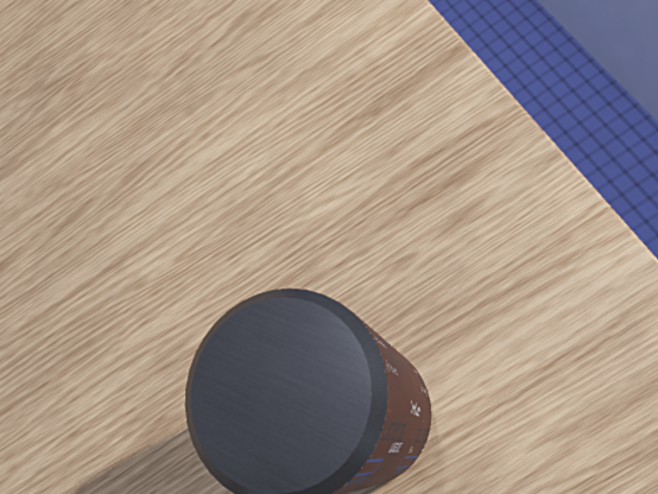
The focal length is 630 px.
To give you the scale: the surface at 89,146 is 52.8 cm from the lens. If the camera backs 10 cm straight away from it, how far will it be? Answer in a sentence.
It works out to 62.8 cm.

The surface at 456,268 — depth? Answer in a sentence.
The distance between the lens and the surface at 456,268 is 41.5 cm.

